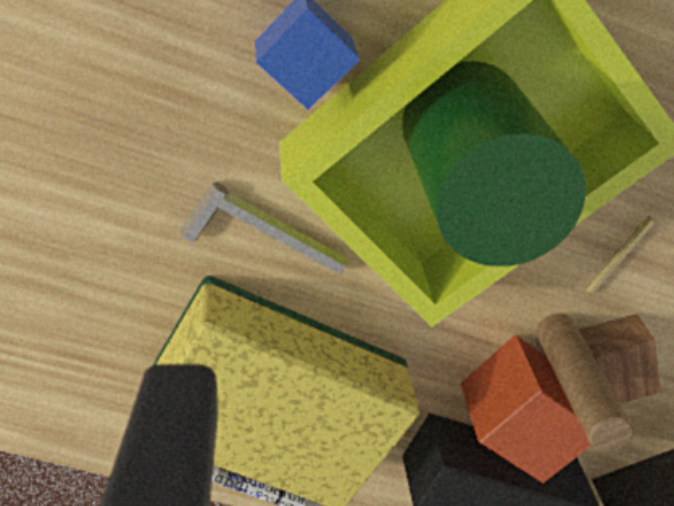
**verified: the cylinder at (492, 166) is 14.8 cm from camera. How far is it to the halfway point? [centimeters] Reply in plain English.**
Going by the figure you gave, it's 7.4 cm.

